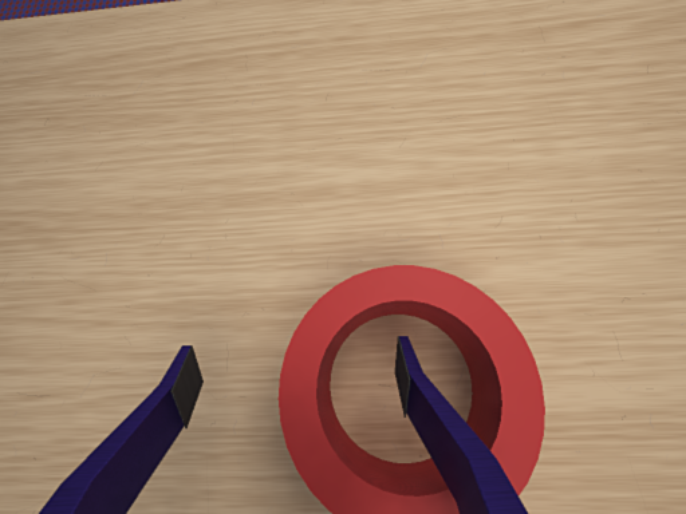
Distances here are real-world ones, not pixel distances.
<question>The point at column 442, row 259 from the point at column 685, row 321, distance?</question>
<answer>Measured point to point, the point at column 442, row 259 and the point at column 685, row 321 are 129 millimeters apart.</answer>
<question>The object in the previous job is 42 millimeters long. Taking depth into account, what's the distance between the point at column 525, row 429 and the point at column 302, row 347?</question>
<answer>Between the point at column 525, row 429 and the point at column 302, row 347, the distance is 95 millimeters.</answer>
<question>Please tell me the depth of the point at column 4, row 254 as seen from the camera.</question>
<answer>The point at column 4, row 254 is at a depth of 240 millimeters.</answer>
